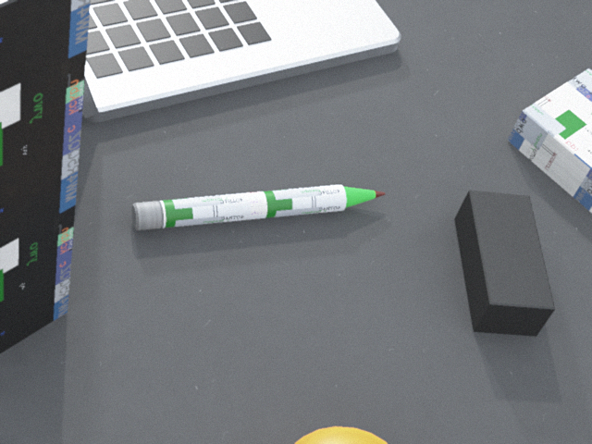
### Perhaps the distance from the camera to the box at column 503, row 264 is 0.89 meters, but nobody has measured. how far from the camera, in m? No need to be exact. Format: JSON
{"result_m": 0.57}

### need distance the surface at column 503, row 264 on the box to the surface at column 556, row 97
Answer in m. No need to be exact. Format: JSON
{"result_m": 0.14}

